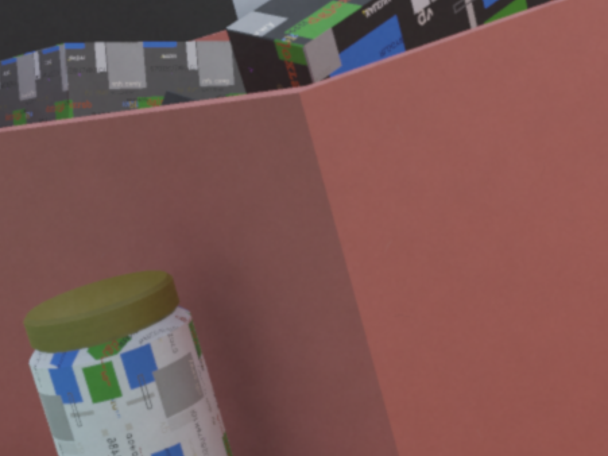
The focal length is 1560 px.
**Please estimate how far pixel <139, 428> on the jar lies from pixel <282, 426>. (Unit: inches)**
Approximately 3 inches.

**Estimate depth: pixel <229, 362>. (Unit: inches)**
Approximately 28.4 inches.

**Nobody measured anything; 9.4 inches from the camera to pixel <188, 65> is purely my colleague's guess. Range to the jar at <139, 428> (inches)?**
Approximately 25.7 inches.

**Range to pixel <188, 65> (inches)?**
Approximately 40.3 inches.

